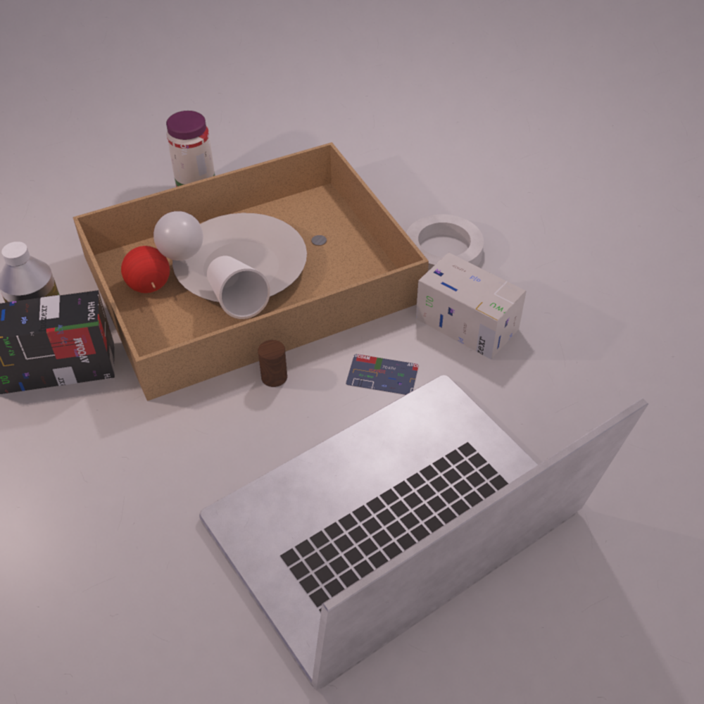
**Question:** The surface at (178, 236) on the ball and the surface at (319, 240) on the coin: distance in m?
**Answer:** 0.223

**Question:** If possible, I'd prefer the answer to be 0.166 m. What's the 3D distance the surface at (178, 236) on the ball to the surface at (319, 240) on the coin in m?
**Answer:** 0.223

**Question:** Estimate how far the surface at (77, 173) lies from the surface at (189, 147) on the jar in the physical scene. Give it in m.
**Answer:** 0.255

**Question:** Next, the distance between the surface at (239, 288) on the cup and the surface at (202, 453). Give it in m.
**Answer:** 0.258

